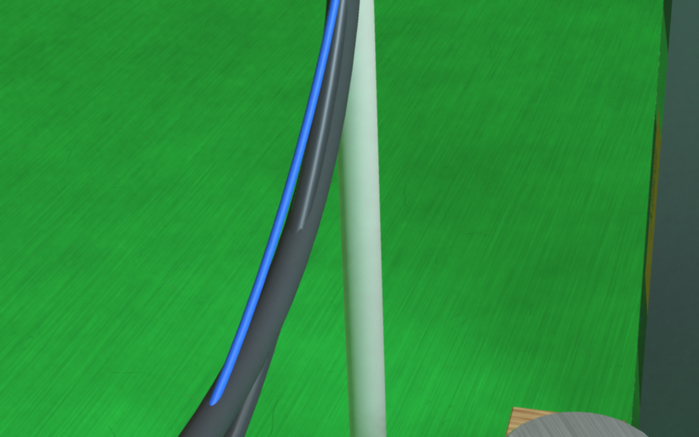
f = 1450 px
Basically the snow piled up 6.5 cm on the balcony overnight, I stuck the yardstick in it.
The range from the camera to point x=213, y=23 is 131 cm.
